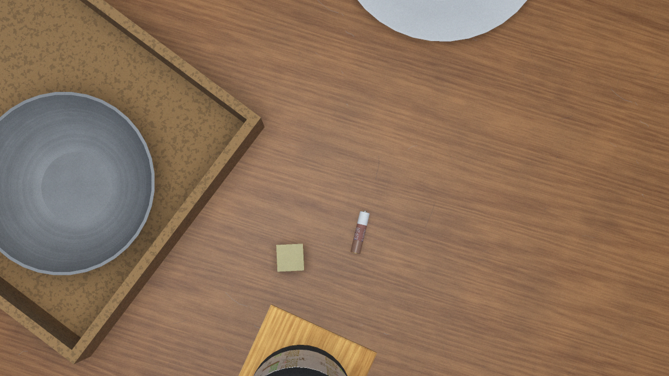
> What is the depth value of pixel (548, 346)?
roughly 41.8 inches
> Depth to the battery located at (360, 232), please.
roughly 41.5 inches
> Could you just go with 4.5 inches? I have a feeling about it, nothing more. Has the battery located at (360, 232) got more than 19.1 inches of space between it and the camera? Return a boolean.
true
